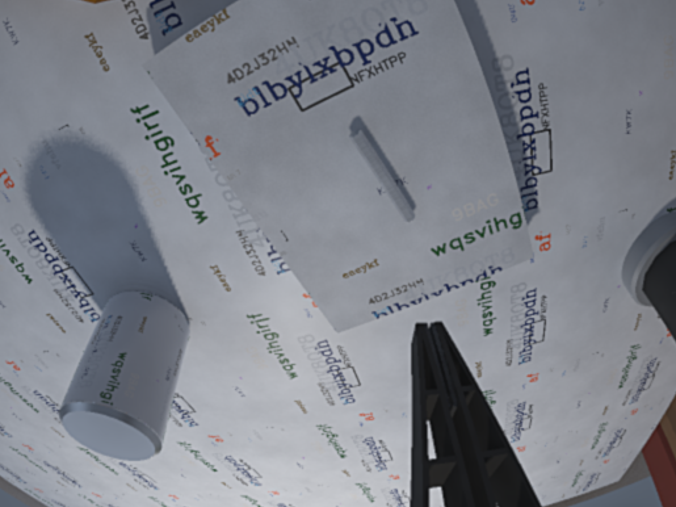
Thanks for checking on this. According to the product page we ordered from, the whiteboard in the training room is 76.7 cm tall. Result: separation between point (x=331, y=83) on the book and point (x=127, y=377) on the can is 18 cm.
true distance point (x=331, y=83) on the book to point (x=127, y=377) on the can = 18 cm
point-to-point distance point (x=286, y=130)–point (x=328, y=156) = 2.3 cm
